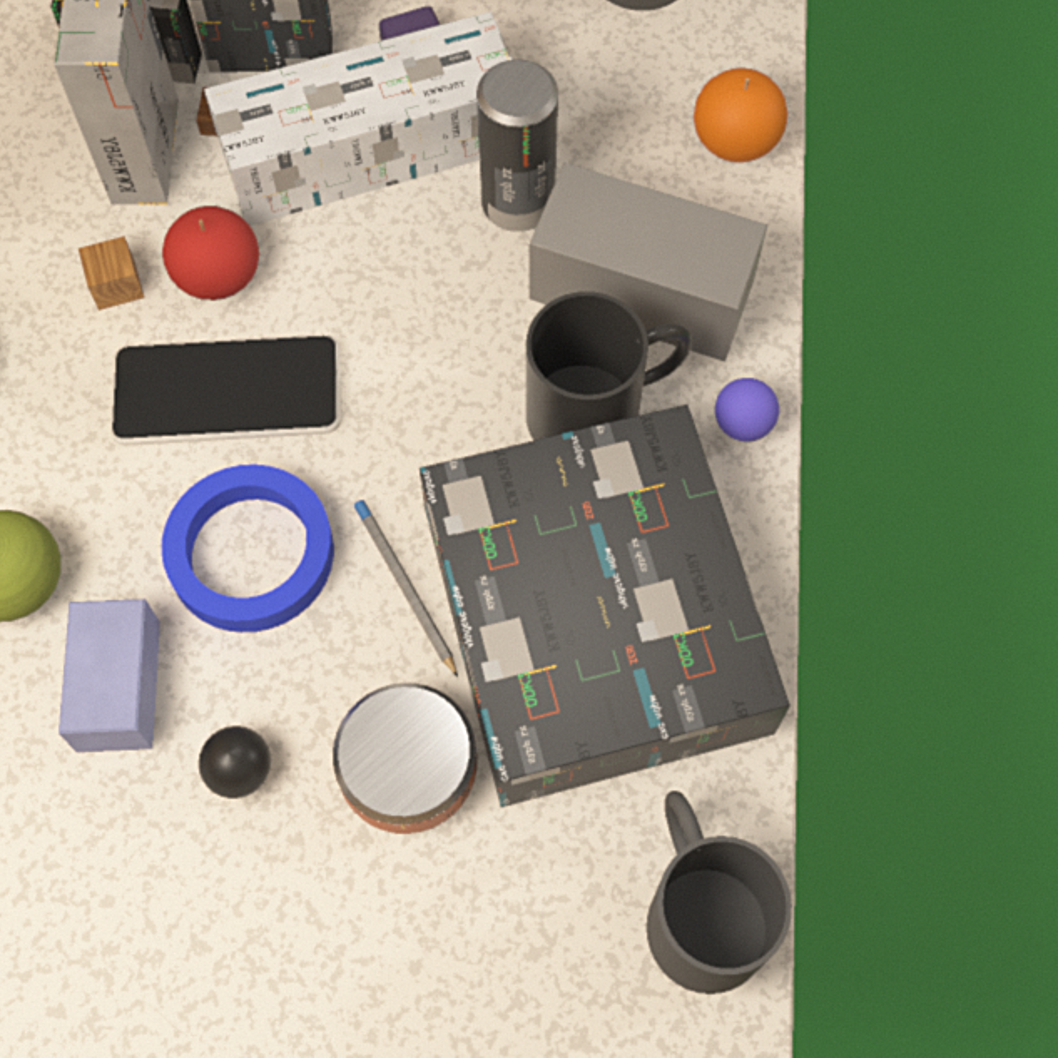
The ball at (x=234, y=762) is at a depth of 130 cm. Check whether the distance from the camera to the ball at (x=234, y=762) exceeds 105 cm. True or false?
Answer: True.
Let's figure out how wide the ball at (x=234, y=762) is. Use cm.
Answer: 5.5 cm.
